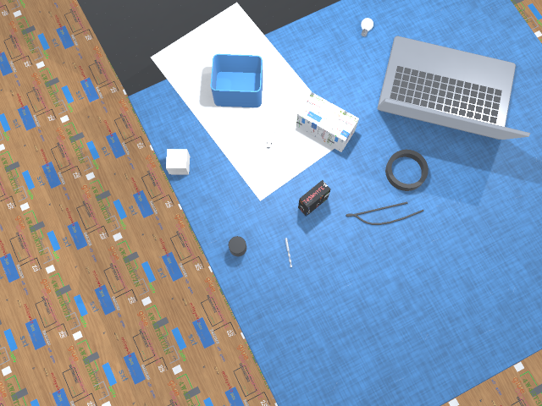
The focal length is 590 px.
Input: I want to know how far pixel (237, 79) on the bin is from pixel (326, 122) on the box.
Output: 0.27 meters
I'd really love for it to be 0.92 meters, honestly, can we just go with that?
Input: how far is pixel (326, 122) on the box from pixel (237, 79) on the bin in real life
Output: 0.27 meters
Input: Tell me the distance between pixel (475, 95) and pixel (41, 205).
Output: 1.48 meters
